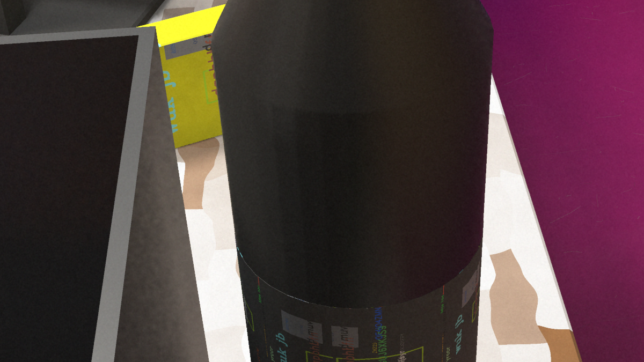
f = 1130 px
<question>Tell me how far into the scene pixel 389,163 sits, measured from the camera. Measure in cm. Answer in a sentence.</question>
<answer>That's 33.2 cm.</answer>
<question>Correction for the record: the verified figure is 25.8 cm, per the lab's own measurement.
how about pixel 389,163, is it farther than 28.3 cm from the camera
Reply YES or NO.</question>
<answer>NO</answer>
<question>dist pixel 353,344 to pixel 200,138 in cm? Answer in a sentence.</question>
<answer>It comes to 27.1 cm.</answer>
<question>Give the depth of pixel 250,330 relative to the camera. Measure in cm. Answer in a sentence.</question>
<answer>It's 32.1 cm away.</answer>
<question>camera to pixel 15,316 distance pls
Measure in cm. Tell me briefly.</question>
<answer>35.6 cm.</answer>
